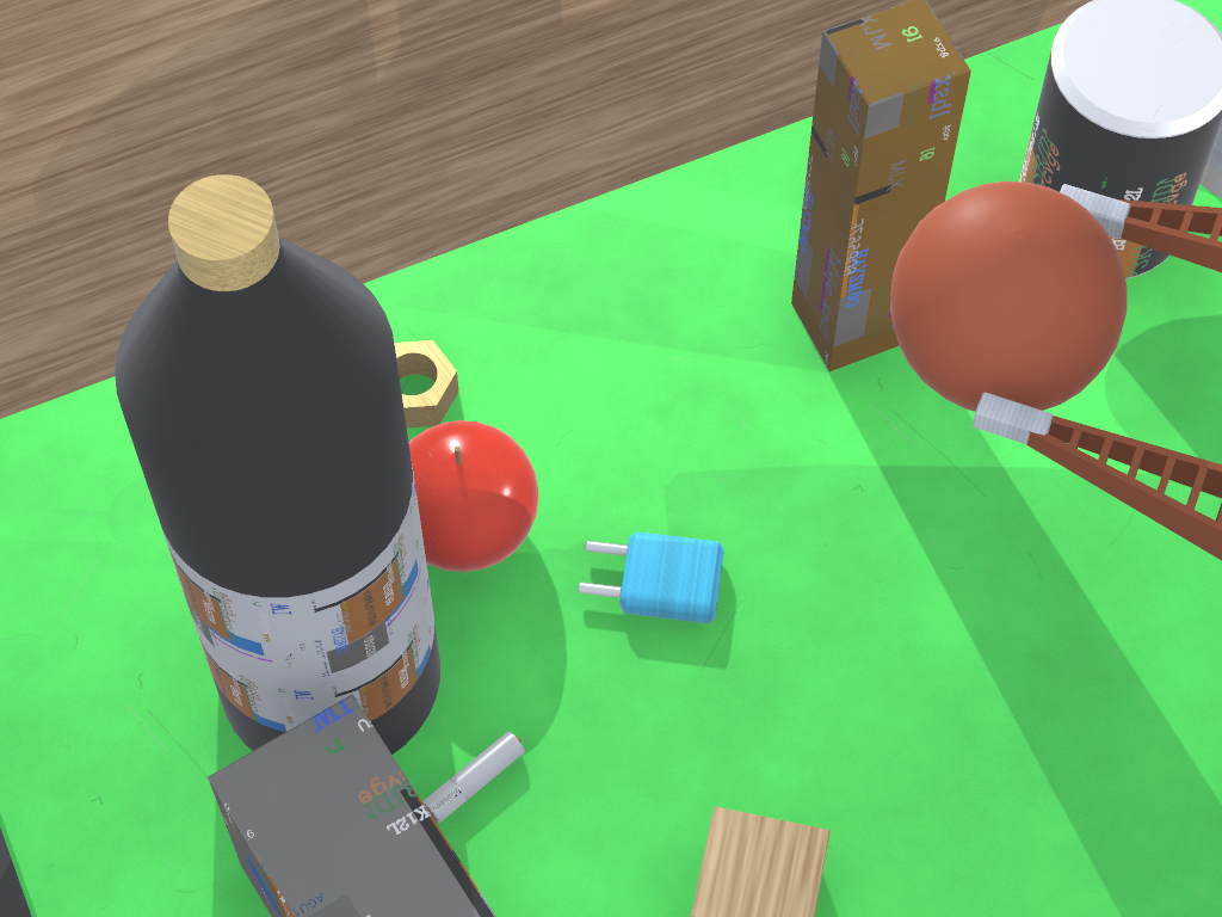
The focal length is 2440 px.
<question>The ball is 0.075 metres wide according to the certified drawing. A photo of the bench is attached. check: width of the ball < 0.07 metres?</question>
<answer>no</answer>
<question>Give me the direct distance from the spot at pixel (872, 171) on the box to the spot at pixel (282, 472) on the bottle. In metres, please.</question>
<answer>0.329</answer>
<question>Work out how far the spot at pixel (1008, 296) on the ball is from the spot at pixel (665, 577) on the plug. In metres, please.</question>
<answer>0.386</answer>
